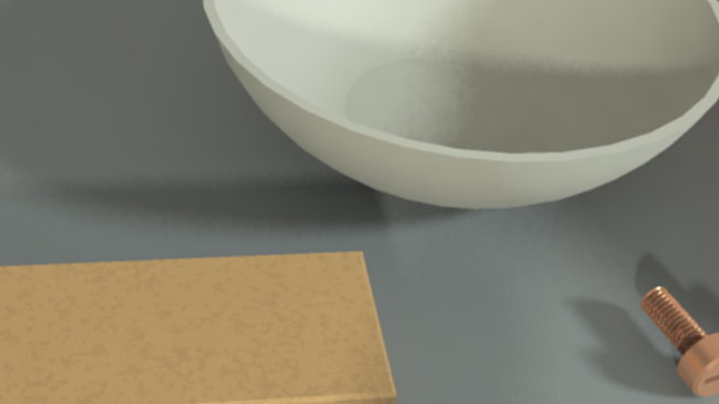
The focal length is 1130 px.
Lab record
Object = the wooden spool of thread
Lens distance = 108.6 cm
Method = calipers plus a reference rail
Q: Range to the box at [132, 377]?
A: The depth of the box at [132, 377] is 22.8 cm.
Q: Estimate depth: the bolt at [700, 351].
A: The distance between the lens and the bolt at [700, 351] is 26.8 cm.
